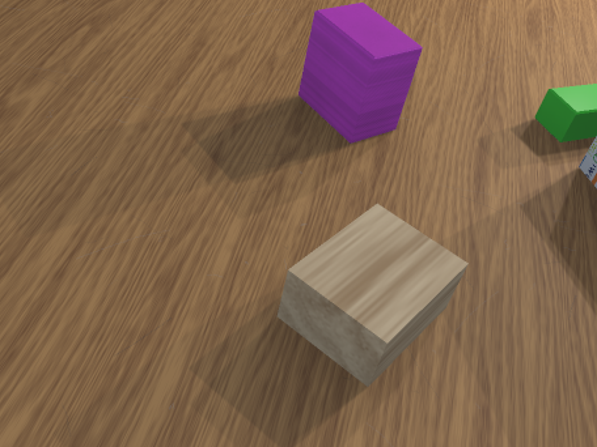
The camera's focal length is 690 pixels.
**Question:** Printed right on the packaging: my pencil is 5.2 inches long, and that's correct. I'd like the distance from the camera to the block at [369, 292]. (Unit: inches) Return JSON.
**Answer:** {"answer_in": 10.3}

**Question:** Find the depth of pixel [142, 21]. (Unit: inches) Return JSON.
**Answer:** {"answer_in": 17.2}

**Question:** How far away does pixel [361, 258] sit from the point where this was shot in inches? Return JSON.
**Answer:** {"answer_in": 10.8}

